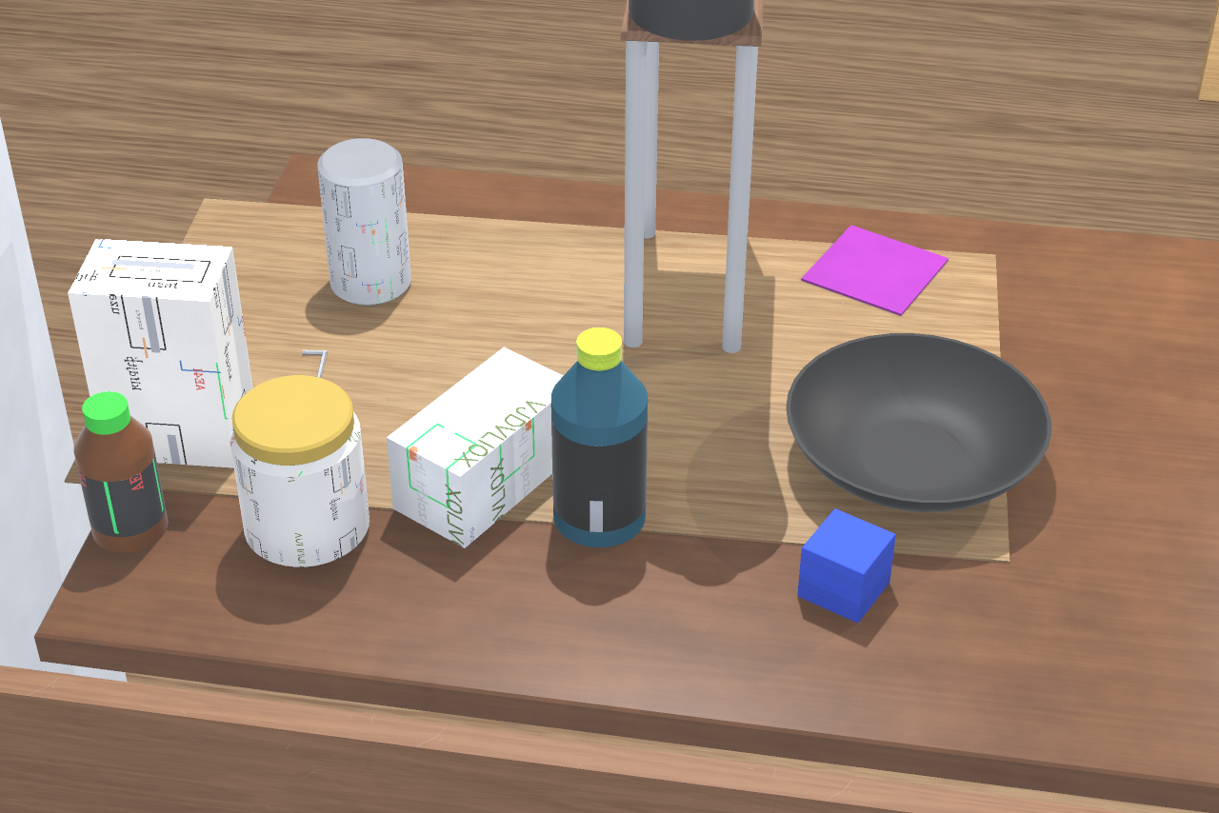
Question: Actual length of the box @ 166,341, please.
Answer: 0.17 m

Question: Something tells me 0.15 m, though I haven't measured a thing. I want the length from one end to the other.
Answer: 0.17 m

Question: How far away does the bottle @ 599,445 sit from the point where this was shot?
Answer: 1.34 m

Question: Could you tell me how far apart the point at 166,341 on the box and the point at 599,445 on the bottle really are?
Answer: 0.31 m

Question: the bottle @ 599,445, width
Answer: 0.06 m

